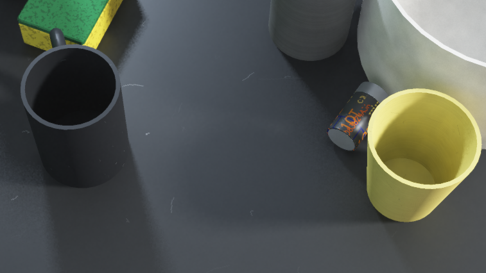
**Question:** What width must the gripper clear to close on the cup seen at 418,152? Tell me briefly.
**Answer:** Just about 9 centimeters.

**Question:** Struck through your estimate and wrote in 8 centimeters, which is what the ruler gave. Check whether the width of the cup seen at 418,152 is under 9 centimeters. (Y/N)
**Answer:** Y.

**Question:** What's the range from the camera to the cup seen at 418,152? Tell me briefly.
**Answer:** That's 63 centimeters.

